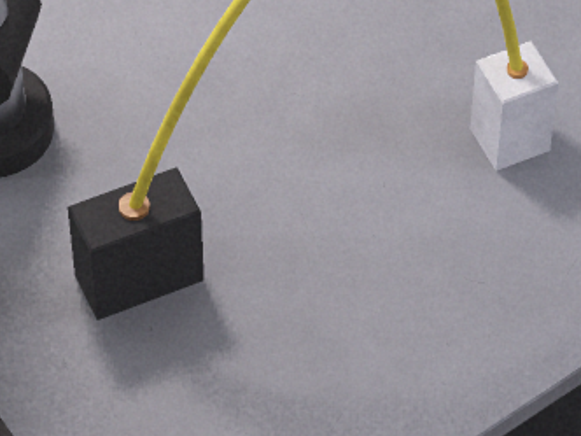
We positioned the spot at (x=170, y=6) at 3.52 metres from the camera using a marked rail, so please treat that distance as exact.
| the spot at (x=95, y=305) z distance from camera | 3.23 metres |
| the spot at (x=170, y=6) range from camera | 3.52 metres |
